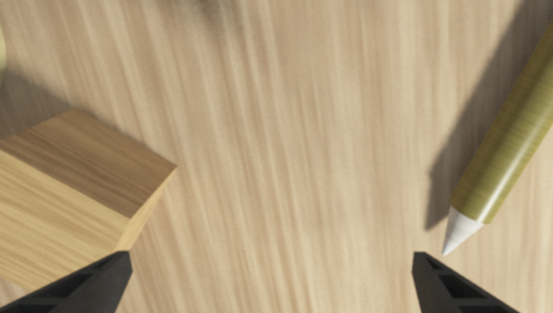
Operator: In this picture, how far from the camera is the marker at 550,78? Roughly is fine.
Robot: That's 14 centimeters.
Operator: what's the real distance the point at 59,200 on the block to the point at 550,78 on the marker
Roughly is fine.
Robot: It comes to 17 centimeters.
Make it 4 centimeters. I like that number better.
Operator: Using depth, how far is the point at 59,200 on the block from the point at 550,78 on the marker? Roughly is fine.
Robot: My estimate is 17 centimeters.
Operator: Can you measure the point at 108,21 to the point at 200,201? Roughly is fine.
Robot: My estimate is 8 centimeters.
